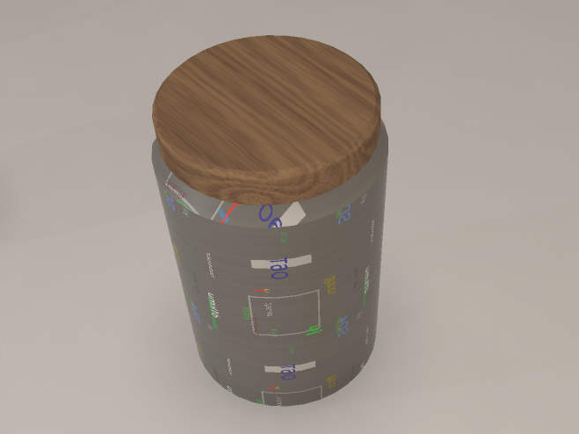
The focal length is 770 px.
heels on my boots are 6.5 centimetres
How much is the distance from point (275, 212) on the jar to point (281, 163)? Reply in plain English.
The straight-line distance between point (275, 212) on the jar and point (281, 163) is 1.7 centimetres.

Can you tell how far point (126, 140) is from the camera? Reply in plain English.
The range from the camera to point (126, 140) is 47.2 centimetres.

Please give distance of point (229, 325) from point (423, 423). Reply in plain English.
The distance from point (229, 325) to point (423, 423) is 10.1 centimetres.

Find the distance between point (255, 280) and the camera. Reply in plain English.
Measured from the camera, point (255, 280) is 27.1 centimetres away.

